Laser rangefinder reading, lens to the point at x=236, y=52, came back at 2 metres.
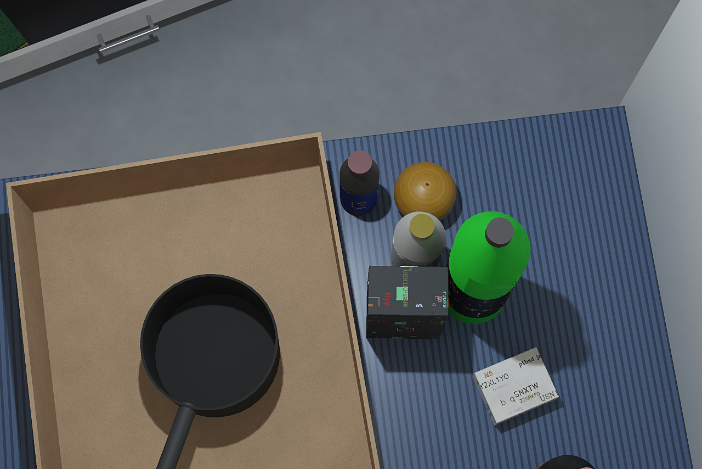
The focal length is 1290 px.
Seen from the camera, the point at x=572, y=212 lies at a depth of 1.4 metres.
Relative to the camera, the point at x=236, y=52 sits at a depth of 2 metres.
